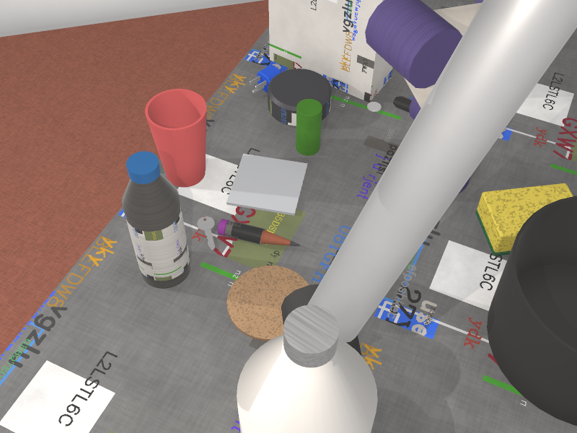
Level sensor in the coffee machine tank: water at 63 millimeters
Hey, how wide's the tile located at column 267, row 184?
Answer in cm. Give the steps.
Distance: about 85.3 cm
Edges: (234, 178), (301, 189)
Apparent size = sqrt((301 - 234)^2 + (189 - 178)^2) = 68 px
Focal length: about 700 px
Physical size = distance * apparent size / focal length = 85.3 * 68 / 700 = 8.3 cm
